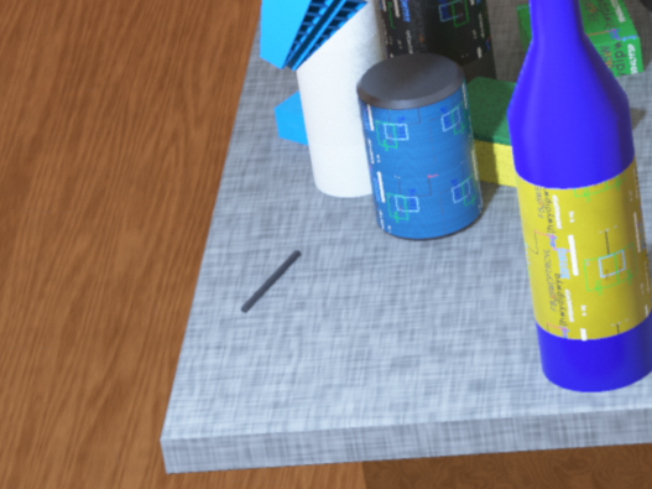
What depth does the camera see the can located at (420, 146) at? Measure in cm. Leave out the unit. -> 282
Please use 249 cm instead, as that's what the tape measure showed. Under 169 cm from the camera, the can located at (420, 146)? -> nope
